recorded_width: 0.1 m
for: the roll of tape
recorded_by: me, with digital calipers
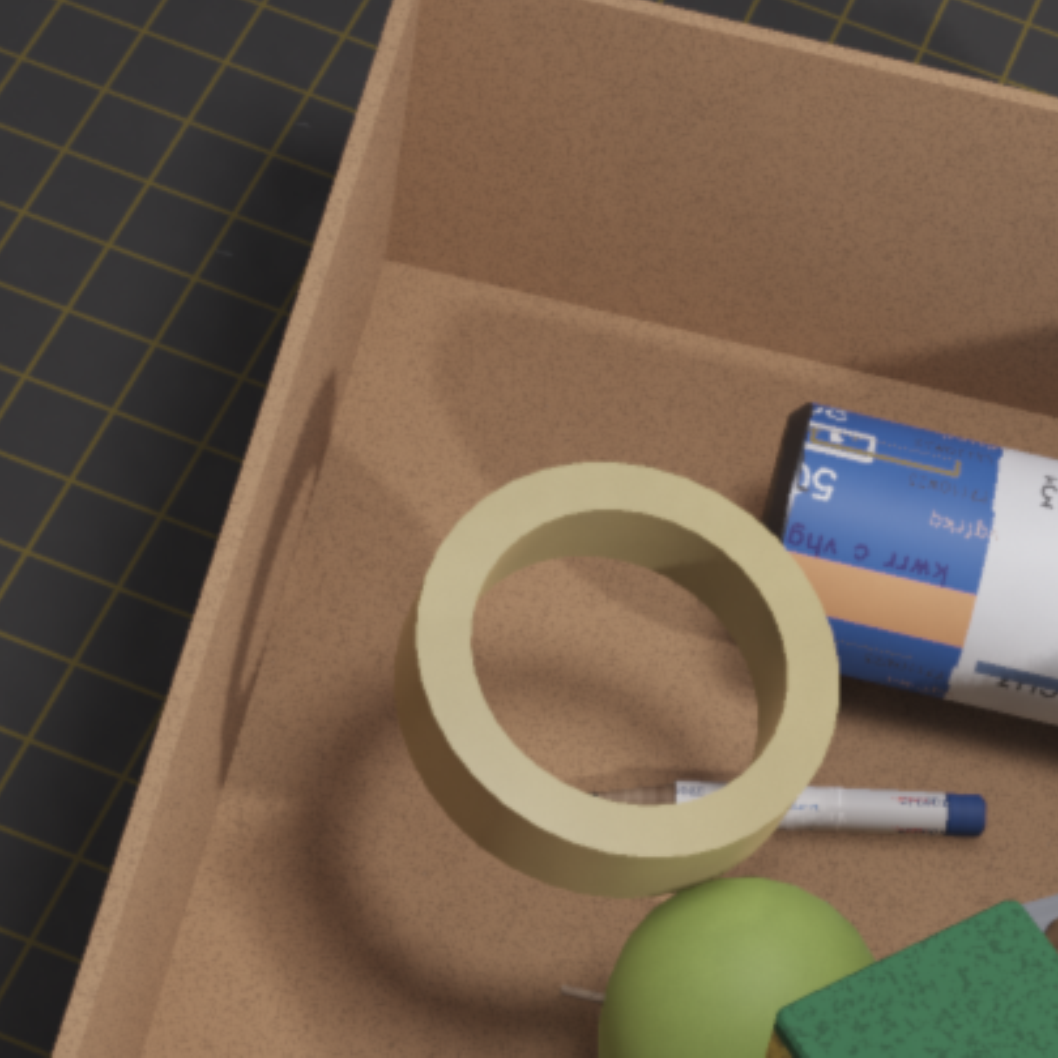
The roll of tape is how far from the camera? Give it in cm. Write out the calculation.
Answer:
Actual size = 10.0 cm (given)
Endpoints: (434, 560), (795, 801)
Apparent size = √((795 − 434)² + (801 − 560)²) = 434 px
Focal length ≈ 3920 px
Depth = focal length × actual size / apparent size = 3920 × 10.0 / 434 = 90.3 cm
